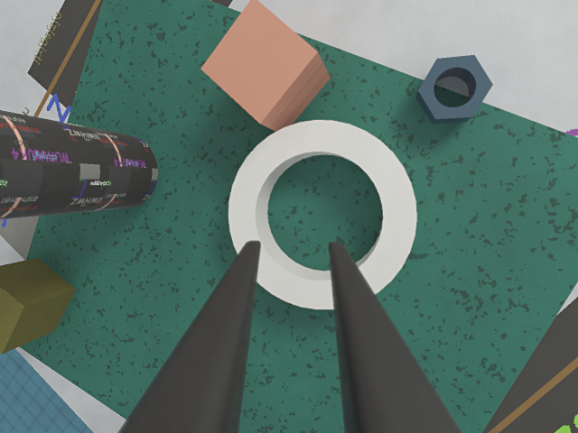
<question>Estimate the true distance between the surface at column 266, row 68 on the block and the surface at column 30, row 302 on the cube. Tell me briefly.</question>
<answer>My estimate is 0.23 metres.</answer>
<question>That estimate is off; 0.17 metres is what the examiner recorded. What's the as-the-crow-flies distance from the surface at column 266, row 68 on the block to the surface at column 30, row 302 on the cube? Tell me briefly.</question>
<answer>I get 0.17 metres.</answer>
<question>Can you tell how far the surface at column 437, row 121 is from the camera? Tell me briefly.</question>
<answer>It's 0.149 metres away.</answer>
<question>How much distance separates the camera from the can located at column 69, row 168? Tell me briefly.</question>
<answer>The camera is 0.136 metres from the can located at column 69, row 168.</answer>
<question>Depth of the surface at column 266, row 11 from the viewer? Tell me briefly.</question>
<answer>That's 0.136 metres.</answer>
